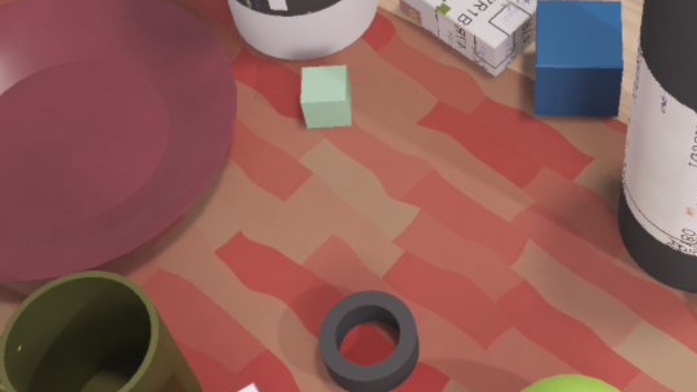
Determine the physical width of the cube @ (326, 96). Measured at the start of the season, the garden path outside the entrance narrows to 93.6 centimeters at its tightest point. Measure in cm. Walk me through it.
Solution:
Distance from the camera ≈ 65.6 cm
Edge pixels: (302, 96), (351, 96)
Span in pixels = 351 - 302 = 49 px
Focal length ≈ 1190 px
Physical span = distance from the camera * span in pixels / focal length = 65.6 * 49 / 1190 = 2.7 cm
